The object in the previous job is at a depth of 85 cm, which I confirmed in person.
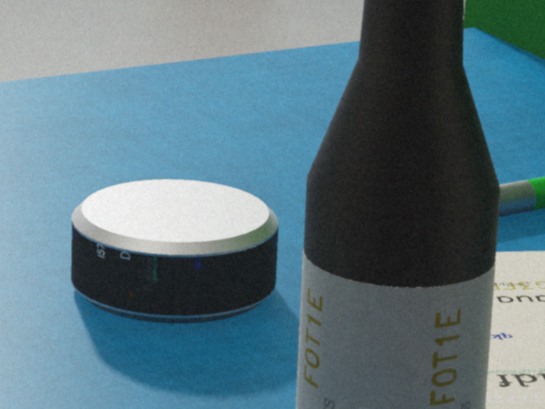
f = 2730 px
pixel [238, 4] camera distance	402 cm.
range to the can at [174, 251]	108 cm.
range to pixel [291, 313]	111 cm.
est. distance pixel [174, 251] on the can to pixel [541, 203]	23 cm.
